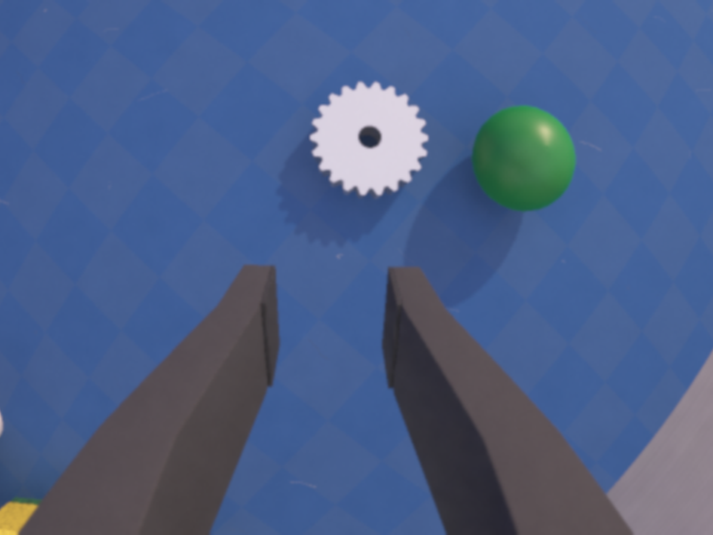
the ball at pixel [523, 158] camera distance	14.7cm
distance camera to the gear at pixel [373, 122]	16.8cm
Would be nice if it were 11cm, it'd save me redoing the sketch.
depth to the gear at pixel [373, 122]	16.8cm
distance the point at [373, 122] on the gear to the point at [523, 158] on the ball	6cm
